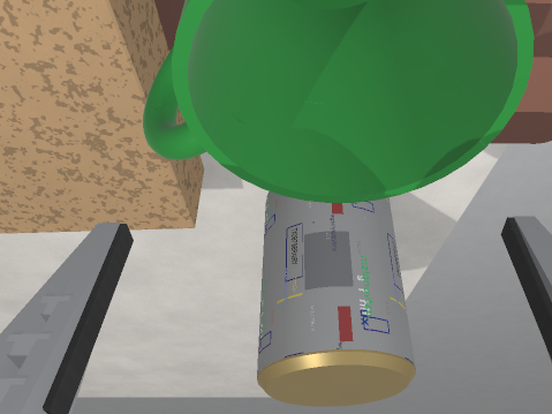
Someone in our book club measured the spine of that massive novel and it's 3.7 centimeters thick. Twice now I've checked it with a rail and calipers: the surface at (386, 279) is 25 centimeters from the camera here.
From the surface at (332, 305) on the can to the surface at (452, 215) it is 15.3 centimeters.
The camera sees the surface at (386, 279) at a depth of 25 centimeters.
